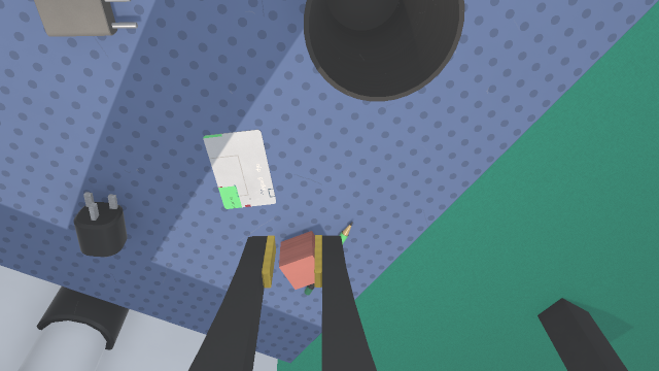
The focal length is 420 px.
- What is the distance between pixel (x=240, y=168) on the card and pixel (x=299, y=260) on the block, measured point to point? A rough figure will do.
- around 11 cm
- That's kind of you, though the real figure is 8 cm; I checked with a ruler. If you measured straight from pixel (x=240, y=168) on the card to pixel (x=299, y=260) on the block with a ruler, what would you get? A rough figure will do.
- 8 cm
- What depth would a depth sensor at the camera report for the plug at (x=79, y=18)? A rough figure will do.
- around 23 cm
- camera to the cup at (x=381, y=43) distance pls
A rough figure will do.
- around 23 cm
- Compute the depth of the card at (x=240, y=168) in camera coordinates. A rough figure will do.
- around 30 cm
